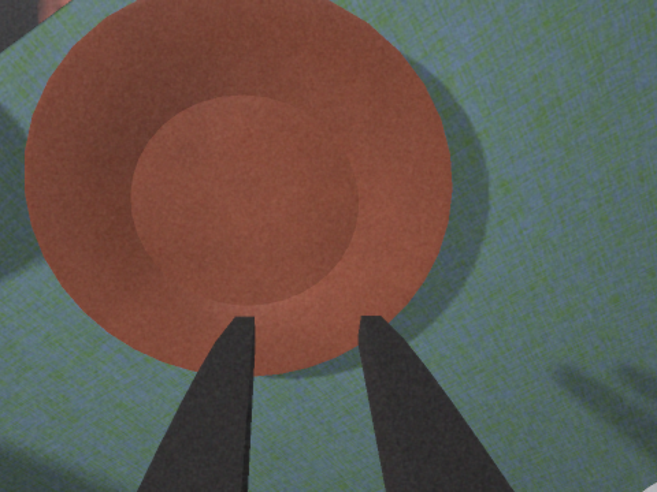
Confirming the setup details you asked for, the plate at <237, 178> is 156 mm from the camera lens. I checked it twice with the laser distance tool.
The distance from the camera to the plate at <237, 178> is 156 mm.
